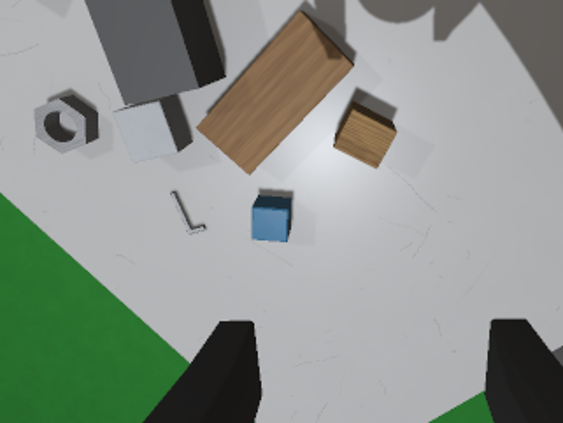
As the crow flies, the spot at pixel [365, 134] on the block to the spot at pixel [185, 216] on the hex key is 0.18m.
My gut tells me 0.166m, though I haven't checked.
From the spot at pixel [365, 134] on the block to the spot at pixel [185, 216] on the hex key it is 0.18m.
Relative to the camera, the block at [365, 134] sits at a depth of 0.33m.
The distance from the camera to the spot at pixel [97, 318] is 1.642m.
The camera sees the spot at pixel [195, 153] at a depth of 0.401m.
